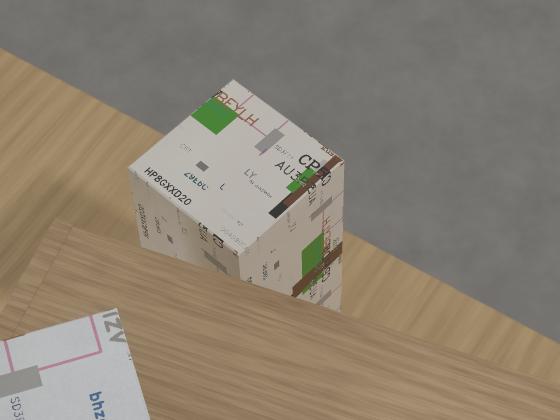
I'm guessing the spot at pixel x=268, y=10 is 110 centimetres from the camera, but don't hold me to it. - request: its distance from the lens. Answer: Its depth is about 213.3 centimetres.
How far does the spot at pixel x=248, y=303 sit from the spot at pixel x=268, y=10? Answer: ~164.9 centimetres
